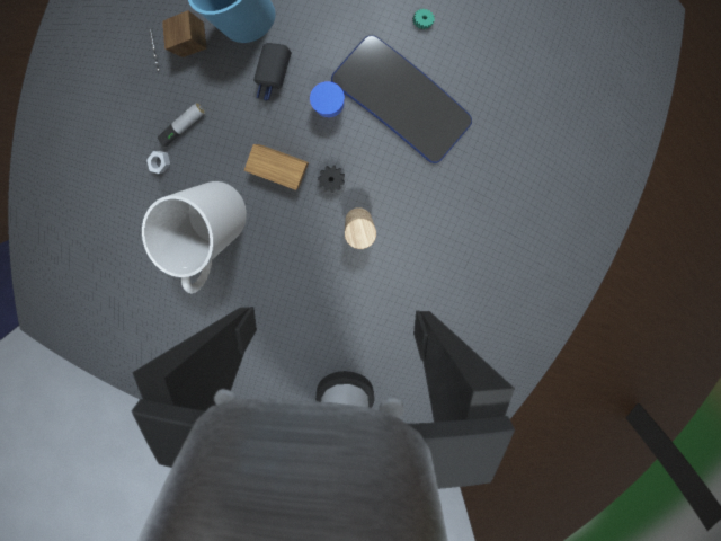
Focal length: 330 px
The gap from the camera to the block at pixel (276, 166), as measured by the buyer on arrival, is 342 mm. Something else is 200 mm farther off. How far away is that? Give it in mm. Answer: Going by the figure you gave, it's 542 mm.
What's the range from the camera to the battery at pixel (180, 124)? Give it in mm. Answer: Relative to the camera, the battery at pixel (180, 124) sits at a depth of 323 mm.
